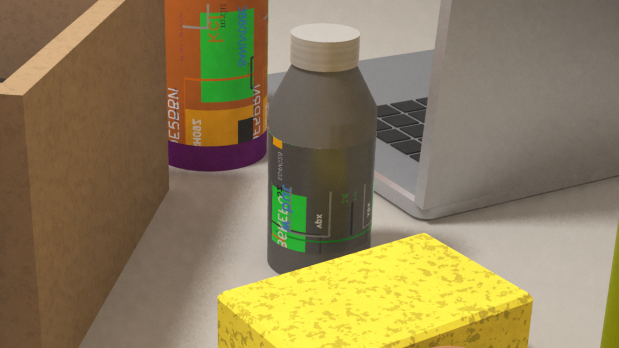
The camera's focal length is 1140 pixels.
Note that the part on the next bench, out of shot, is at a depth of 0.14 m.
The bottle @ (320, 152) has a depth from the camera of 0.49 m.
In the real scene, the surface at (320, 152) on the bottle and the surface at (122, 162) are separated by 0.09 m, point to point.
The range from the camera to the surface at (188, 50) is 0.6 m.
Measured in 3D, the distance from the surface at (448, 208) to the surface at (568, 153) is 0.08 m.
